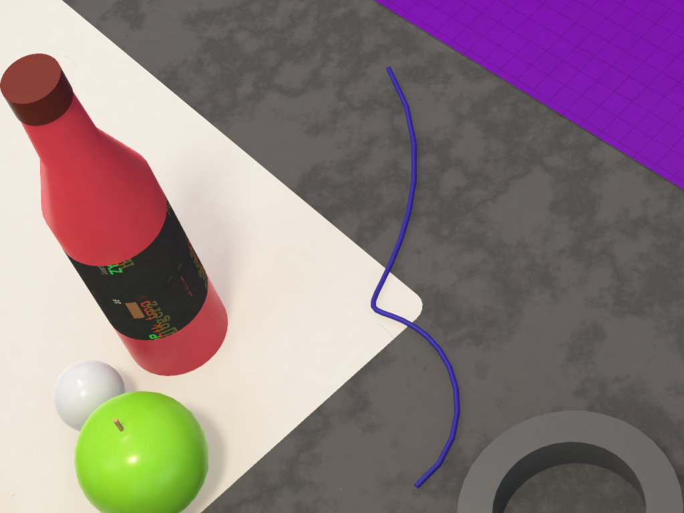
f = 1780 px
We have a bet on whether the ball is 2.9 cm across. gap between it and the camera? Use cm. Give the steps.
True size ≈ 3.9 cm
Edge pixels: (57, 413), (111, 367)
Size in the image = √((111 − 57)² + (413 − 367)²) = 71 px
Depth = focal length × true size / size in the image = 1780 × 3.9 / 71 = 97.8 cm
